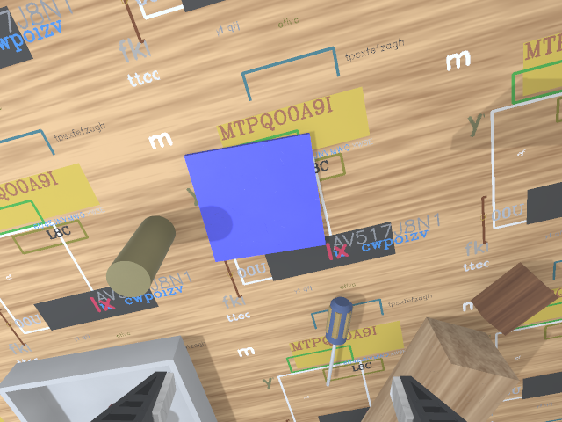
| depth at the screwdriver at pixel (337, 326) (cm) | 30.5 |
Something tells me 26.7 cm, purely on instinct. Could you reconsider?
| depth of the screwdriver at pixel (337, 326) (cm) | 30.5 |
